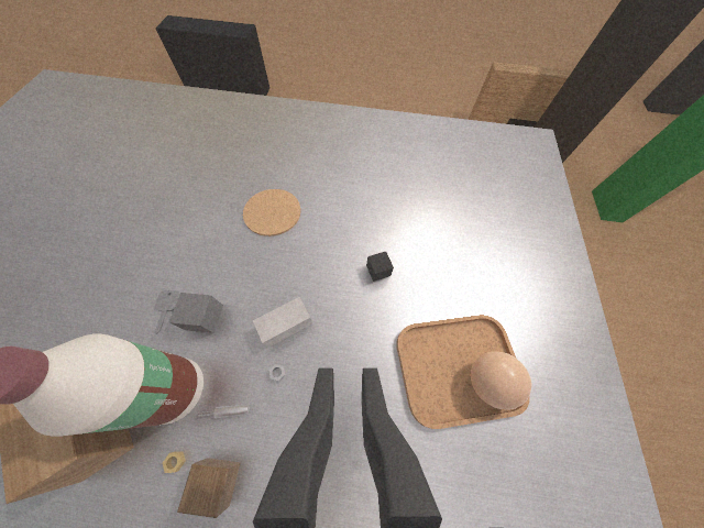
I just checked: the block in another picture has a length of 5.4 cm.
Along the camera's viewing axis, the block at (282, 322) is 31.8 cm out.
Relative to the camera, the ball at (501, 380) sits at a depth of 26.8 cm.
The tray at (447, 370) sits 32.2 cm from the camera.
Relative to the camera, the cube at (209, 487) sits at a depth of 24.3 cm.
